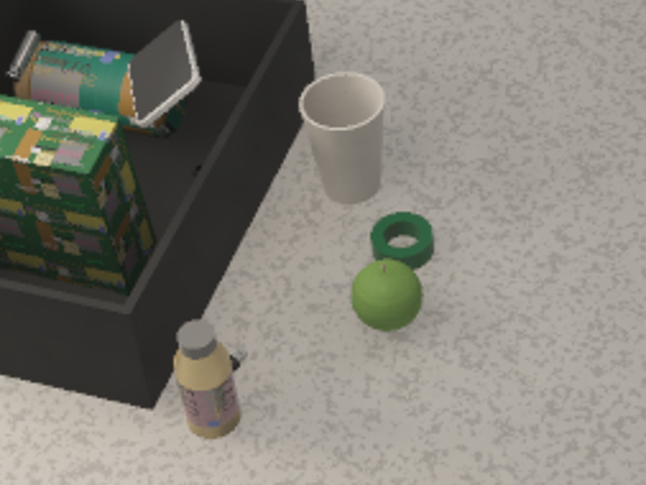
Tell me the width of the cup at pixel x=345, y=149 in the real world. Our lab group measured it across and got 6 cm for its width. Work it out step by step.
True size ≈ 6.0 cm (given)
No estimate is needed, so the answer is 6.0 cm.
